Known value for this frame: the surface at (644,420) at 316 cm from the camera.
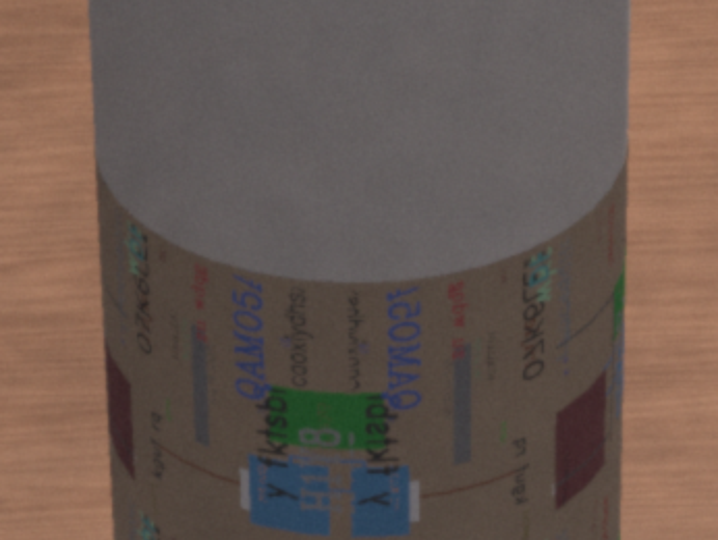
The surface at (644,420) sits 316 cm from the camera.
